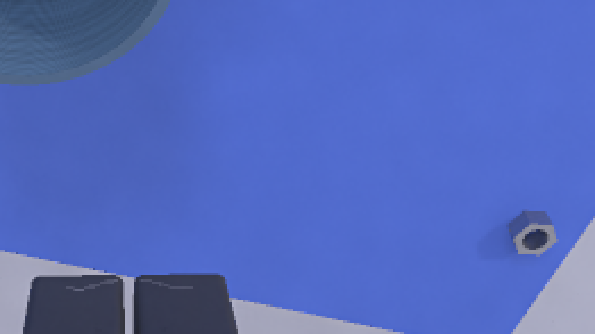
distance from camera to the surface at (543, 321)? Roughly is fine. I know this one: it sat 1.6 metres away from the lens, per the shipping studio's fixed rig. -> It's 1.6 metres, as stated.
